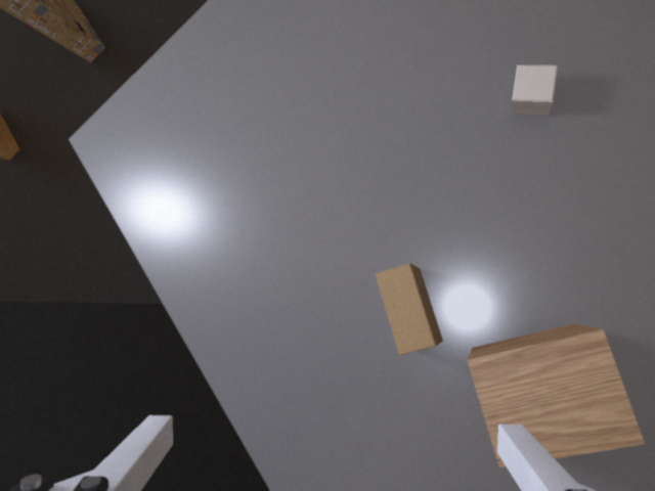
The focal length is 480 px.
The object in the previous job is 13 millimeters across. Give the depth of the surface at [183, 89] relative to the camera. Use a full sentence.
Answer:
Seen from the camera, the surface at [183, 89] lies at a depth of 493 millimeters.
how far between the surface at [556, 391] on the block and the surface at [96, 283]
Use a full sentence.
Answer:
Between the surface at [556, 391] on the block and the surface at [96, 283], the distance is 1492 millimeters.
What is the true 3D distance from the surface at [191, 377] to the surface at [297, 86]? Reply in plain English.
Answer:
Straight-line distance, the surface at [191, 377] to the surface at [297, 86]: 724 millimeters.
